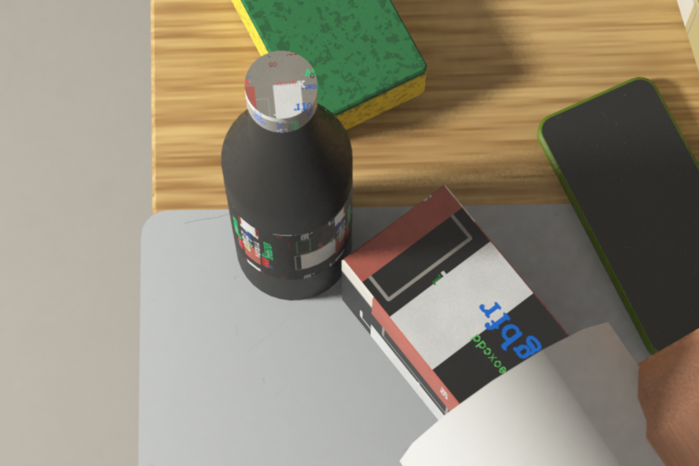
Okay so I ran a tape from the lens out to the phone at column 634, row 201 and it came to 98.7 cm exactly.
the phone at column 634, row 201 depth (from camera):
98.7 cm
